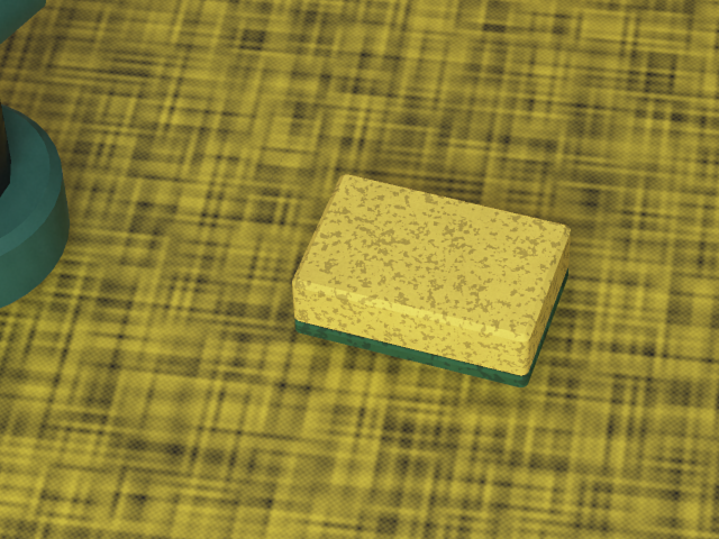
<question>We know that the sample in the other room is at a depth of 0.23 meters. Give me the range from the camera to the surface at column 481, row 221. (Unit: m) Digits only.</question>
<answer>0.99</answer>
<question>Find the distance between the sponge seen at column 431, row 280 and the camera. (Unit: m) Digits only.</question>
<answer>0.973</answer>
